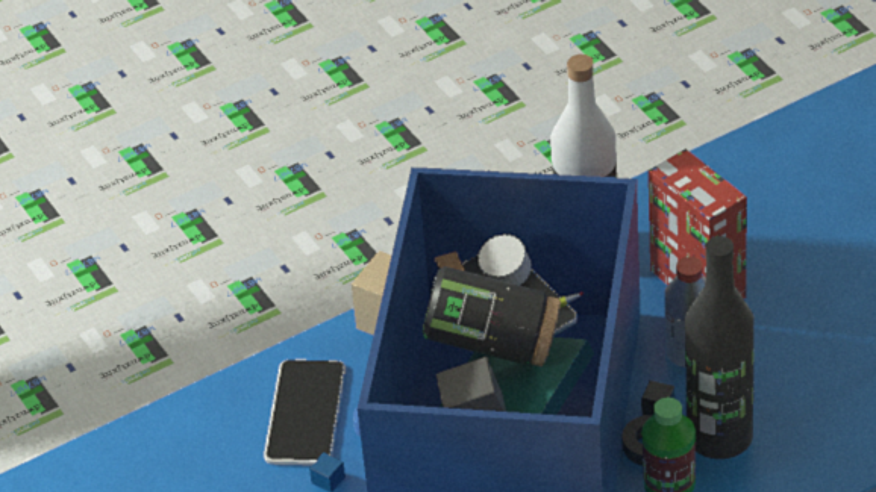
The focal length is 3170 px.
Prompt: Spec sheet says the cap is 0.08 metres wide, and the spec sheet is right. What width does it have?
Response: The stated value is 0.08 metres.

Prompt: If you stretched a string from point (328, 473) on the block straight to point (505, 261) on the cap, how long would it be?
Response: Straight line: 0.42 metres.

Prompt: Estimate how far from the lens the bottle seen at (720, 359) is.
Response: The depth is 4.66 metres.

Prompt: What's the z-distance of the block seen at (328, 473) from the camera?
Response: It's 4.81 metres away.

